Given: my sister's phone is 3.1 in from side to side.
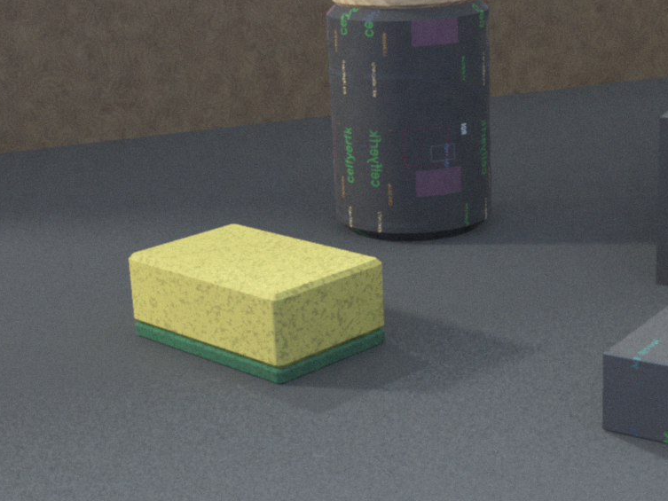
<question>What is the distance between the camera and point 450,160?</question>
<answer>Roughly 27 in.</answer>
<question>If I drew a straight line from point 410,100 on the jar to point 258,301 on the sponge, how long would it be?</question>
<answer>Roughly 7 in.</answer>
